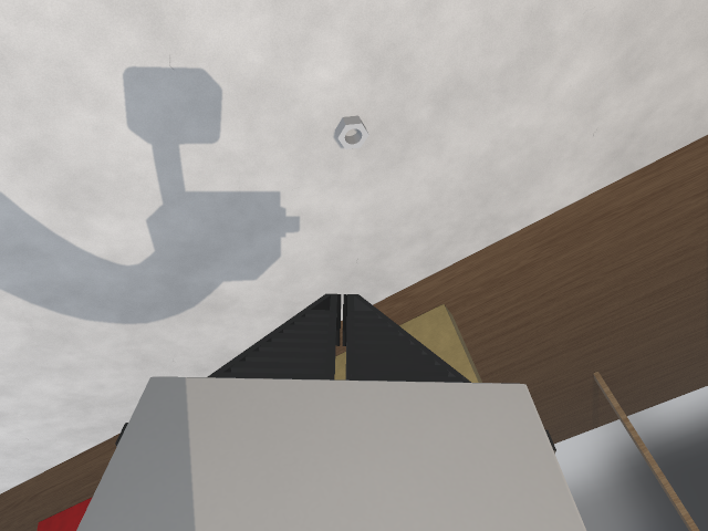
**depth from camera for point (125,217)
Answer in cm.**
About 32.8 cm

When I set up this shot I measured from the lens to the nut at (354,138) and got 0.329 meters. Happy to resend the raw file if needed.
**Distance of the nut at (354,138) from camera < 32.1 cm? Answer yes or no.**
No

